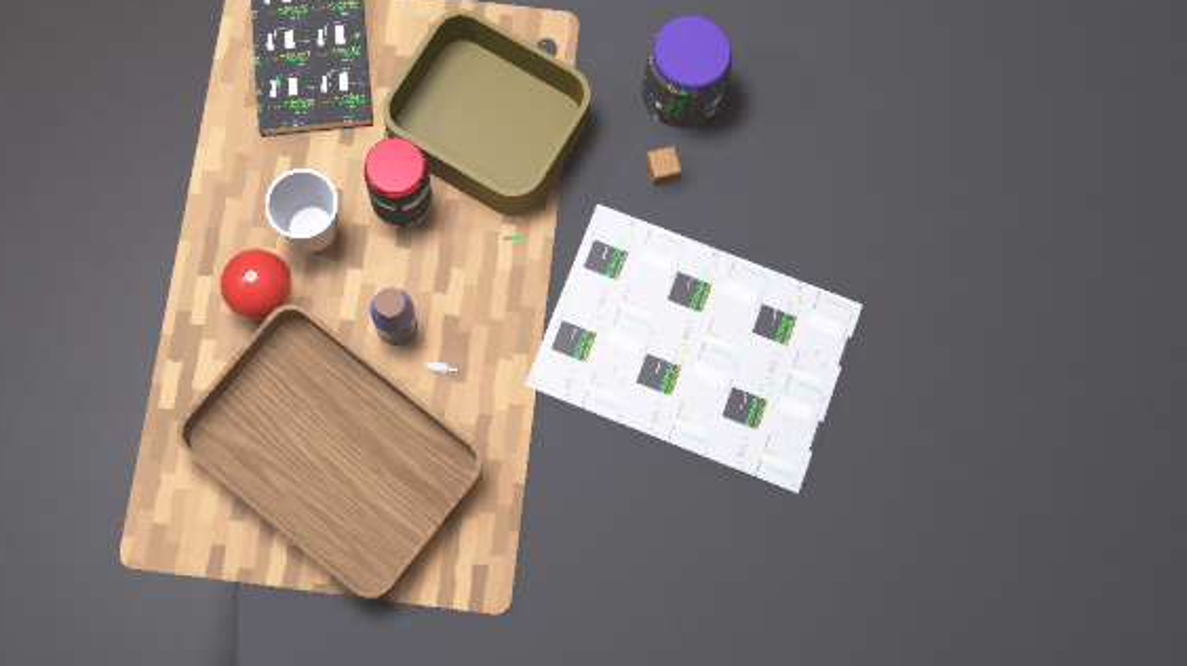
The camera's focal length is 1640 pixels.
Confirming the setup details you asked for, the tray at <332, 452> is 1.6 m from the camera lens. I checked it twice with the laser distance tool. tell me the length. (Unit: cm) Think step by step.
Distance from the camera ≈ 160.0 cm (your figure)
Edge pixels: (228, 362), (435, 535)
Size in the image = √((435 - 228)² + (535 - 362)²) = 270 px
Real size = distance from the camera · size in the image / focal length = 160.0 · 270 / 1640 = 26.3 cm
